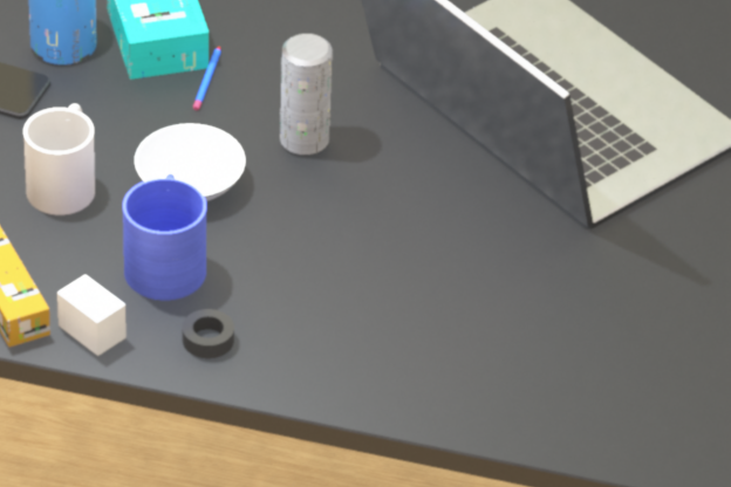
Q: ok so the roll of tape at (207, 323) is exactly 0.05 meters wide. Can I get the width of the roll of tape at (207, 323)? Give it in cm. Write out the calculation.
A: Actual size = 5.0 cm, as given
Answer: 5.0 cm
